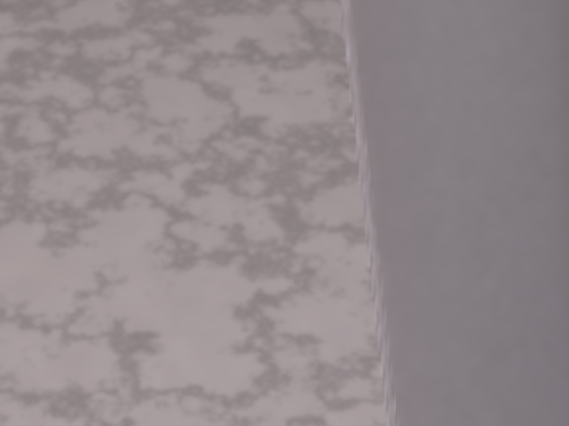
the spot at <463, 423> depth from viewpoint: 235 mm
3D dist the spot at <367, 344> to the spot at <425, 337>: 1917 mm
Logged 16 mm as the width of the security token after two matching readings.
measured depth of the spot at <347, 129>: 2473 mm
